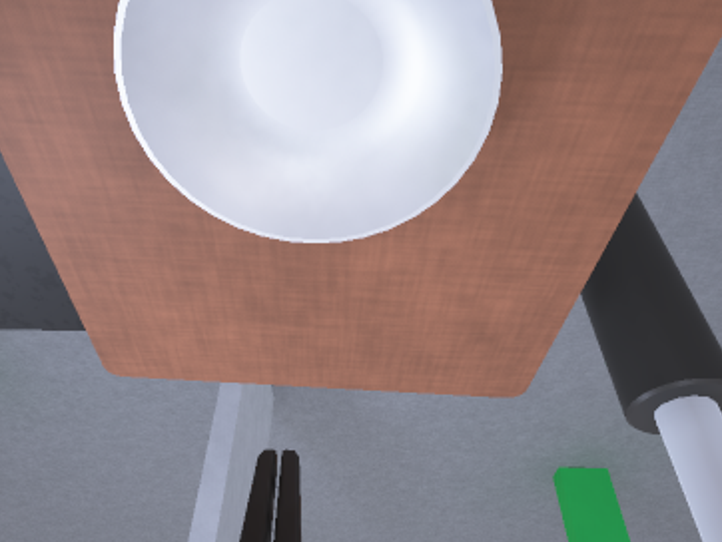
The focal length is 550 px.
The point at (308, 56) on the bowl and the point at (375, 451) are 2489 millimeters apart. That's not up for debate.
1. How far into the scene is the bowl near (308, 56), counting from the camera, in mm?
274
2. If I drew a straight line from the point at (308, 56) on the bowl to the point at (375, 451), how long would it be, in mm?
2489
